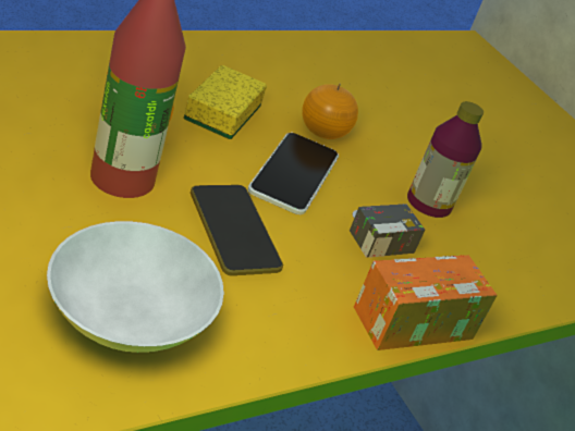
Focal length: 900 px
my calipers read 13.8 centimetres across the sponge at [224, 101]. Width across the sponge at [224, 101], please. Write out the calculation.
True size ≈ 13.8 cm (as stated)
So the width is 13.8 cm.
